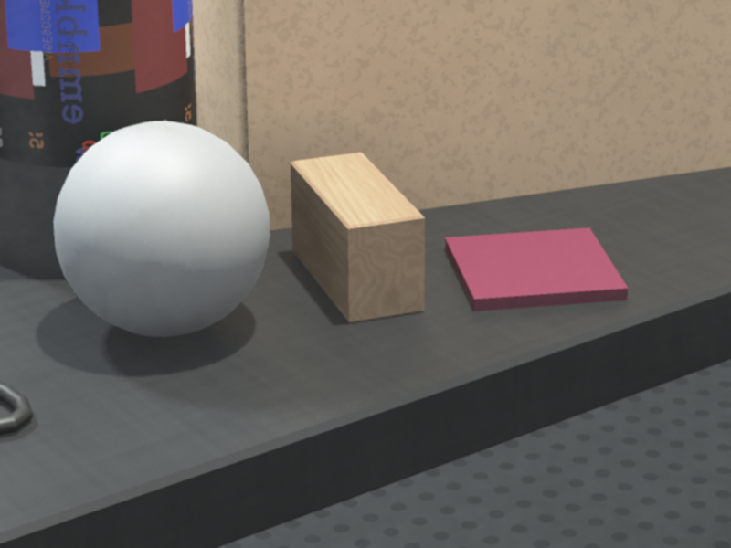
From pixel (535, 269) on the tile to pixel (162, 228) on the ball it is 0.14 meters.
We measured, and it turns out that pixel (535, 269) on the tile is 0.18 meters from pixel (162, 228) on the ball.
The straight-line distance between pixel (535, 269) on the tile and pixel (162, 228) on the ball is 0.18 meters.
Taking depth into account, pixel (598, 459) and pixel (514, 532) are 0.2 meters apart.
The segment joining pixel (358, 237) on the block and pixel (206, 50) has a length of 0.18 meters.
